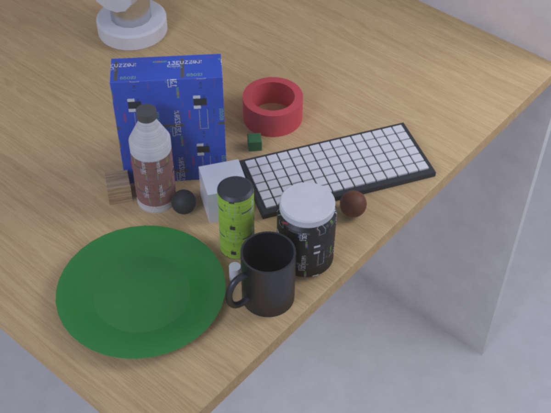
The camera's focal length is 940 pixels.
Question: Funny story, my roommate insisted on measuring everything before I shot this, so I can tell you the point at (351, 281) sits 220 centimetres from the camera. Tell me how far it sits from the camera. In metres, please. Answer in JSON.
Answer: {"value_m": 2.2}

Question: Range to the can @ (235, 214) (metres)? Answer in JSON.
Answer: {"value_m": 1.14}

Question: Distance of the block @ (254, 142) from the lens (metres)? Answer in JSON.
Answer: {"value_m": 1.33}

